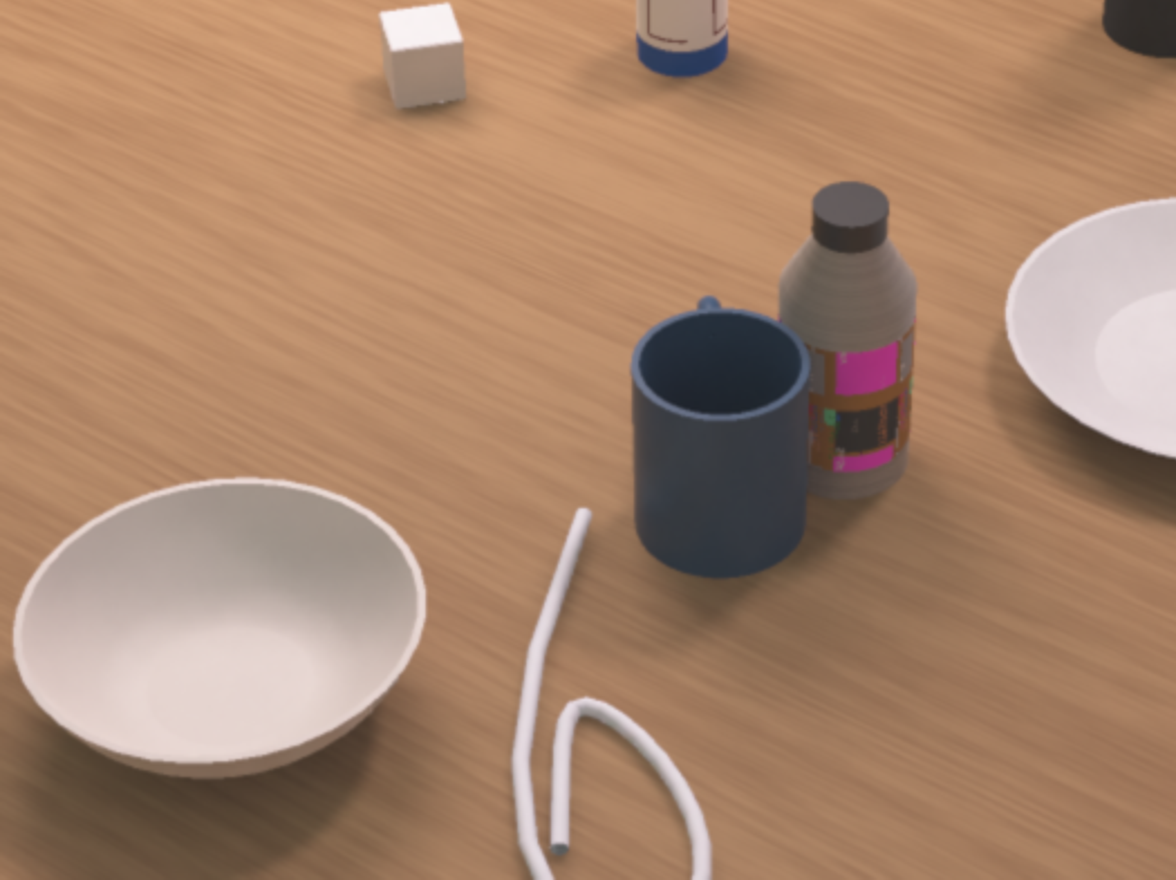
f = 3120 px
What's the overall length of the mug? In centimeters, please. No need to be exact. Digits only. 11
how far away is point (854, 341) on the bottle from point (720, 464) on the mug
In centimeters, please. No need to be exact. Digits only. 7
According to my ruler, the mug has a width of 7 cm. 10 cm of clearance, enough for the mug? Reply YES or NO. YES.
